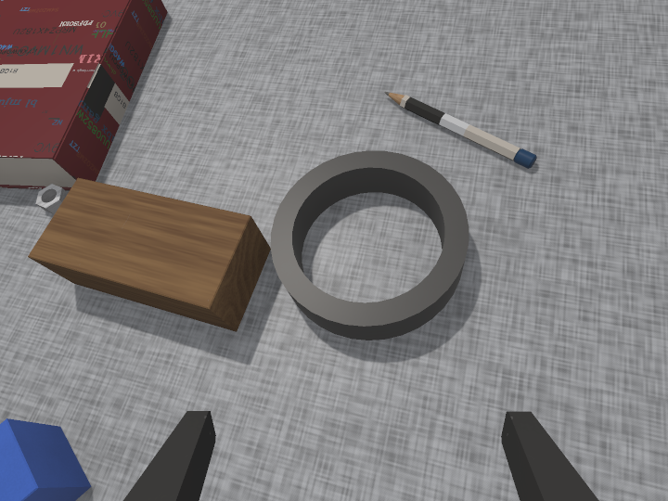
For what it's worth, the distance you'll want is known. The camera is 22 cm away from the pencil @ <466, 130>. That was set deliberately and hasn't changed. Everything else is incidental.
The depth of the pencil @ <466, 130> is 22 cm.
